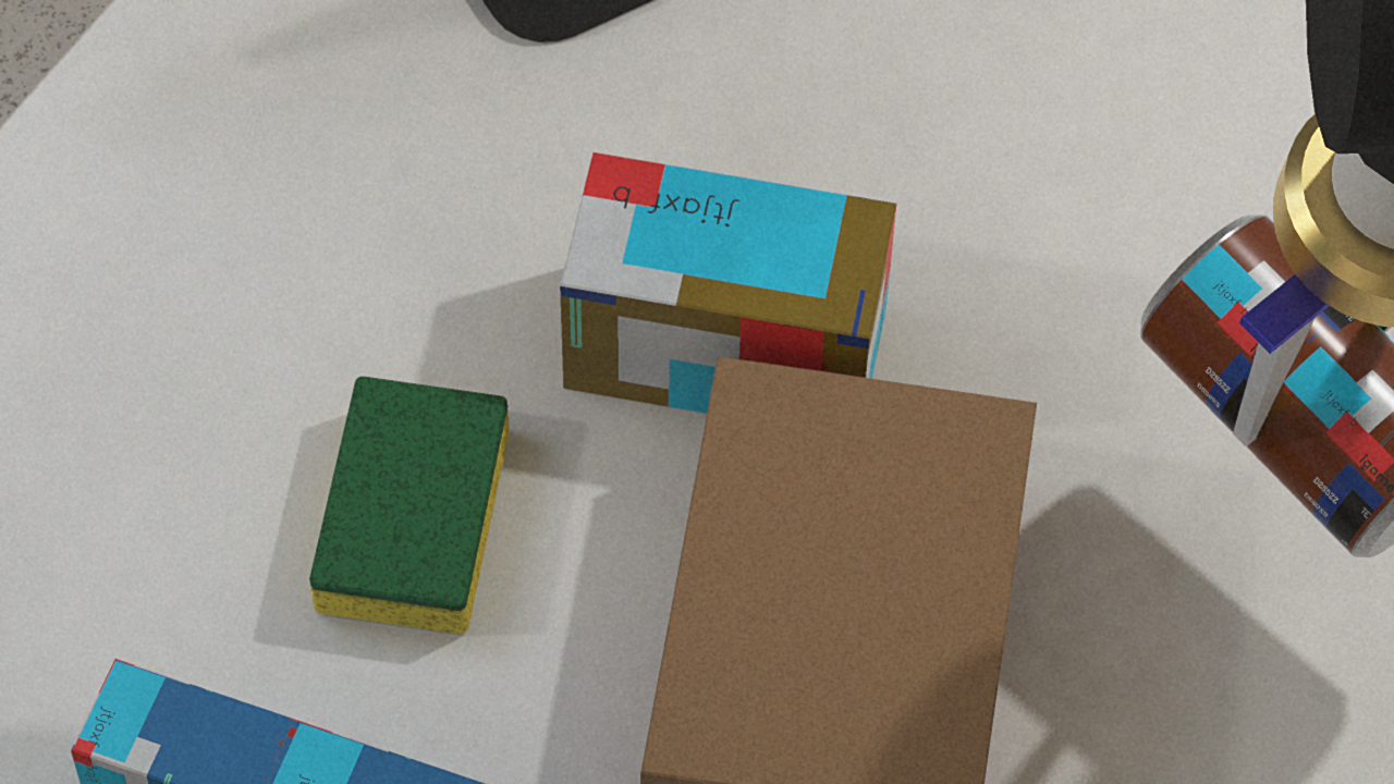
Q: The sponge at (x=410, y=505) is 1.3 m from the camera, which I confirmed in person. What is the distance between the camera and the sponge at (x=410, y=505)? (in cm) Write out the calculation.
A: Depth ≈ 130.0 cm (from the question)
Answer: 130.0 cm
